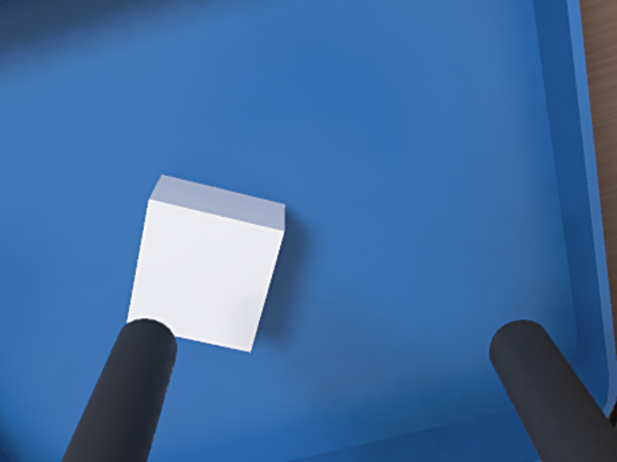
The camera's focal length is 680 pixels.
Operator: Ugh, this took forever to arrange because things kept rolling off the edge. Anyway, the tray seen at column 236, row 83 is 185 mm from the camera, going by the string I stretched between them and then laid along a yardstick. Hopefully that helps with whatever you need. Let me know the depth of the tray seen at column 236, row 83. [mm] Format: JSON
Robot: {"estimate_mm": 185}
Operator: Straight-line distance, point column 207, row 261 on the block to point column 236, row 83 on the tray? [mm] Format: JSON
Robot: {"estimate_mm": 49}
